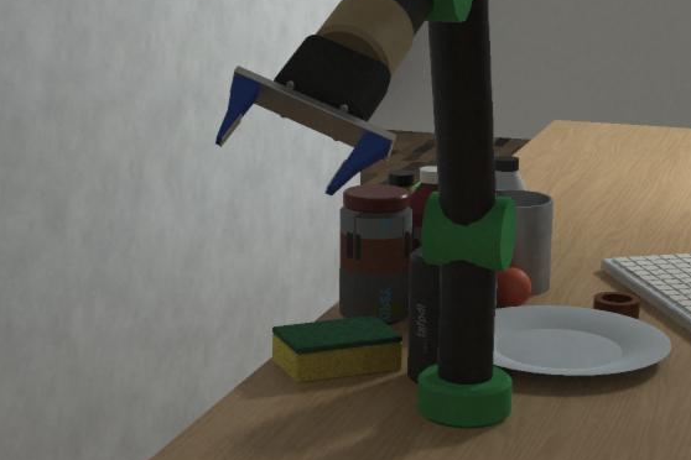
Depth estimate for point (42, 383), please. Estimated at 1.81 m.
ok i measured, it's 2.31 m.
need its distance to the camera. No need to estimate: it's 2.31 m.
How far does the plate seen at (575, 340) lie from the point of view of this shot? The camera is 1.98 m from the plate seen at (575, 340).
